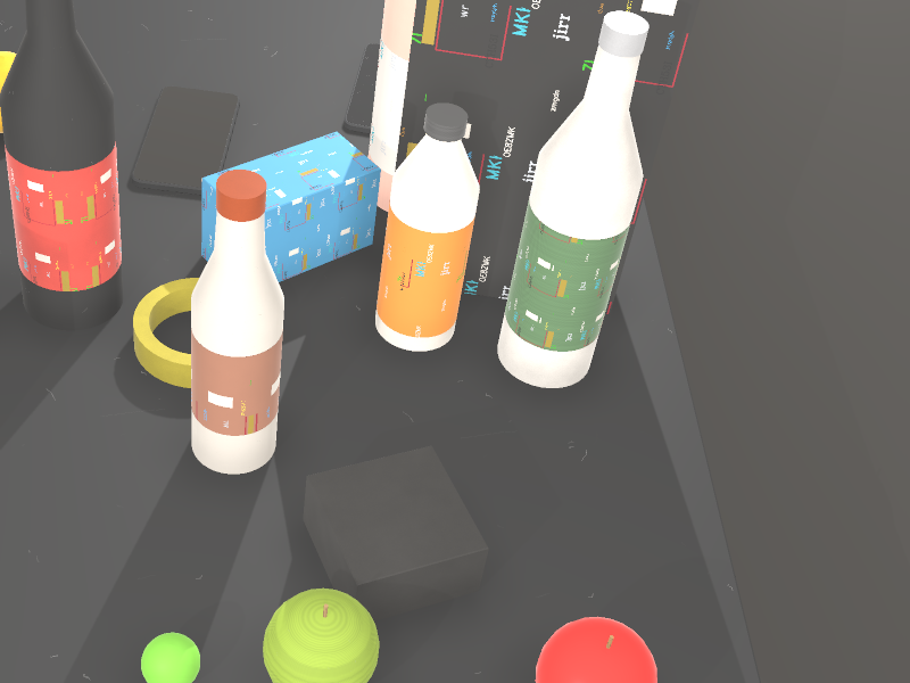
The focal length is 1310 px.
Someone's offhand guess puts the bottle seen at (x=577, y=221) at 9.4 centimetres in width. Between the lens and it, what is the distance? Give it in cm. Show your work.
Physical size ≈ 7.4 cm
Endpoints: (531, 187), (633, 210)
Size in the image = √((633 − 531)² + (210 − 187)²) = 105 px
Distance = focal length × physical size ÷ size in the image = 1310 × 7.4 ÷ 105 = 92.3 cm
